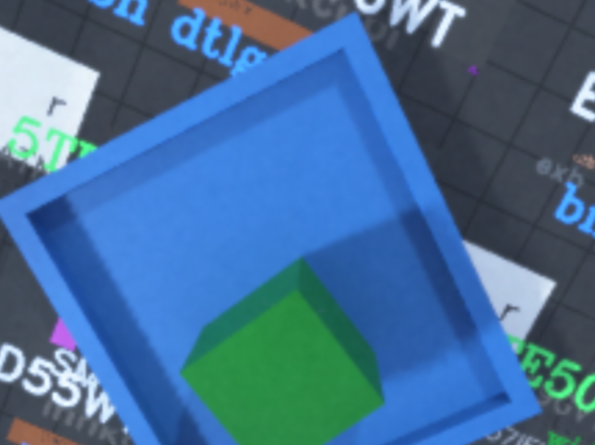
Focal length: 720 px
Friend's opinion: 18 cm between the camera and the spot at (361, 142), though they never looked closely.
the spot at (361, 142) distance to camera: 21.2 cm
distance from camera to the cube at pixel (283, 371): 18.5 cm
